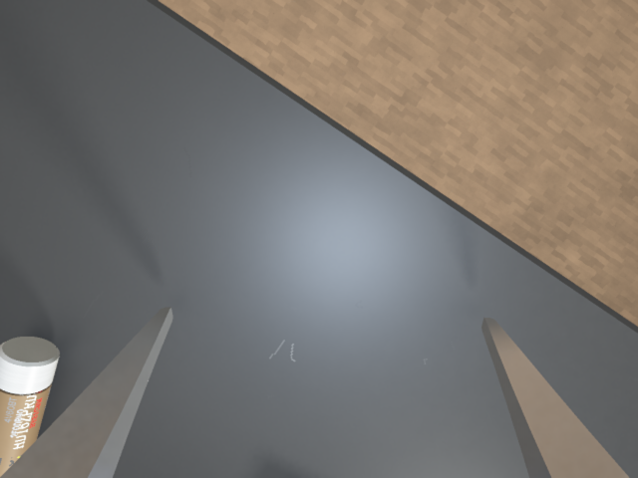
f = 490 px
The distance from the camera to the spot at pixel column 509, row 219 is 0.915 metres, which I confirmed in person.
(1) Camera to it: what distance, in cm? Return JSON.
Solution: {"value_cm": 91.5}
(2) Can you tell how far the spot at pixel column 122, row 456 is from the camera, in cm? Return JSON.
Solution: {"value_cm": 18.6}
